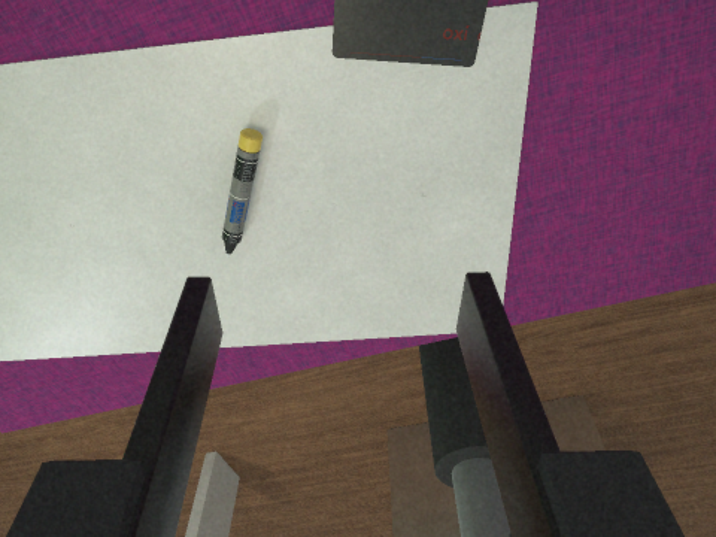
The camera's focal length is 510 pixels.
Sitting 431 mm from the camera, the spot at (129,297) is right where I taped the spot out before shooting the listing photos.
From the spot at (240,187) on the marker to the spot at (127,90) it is 92 mm.
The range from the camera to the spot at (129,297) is 431 mm.
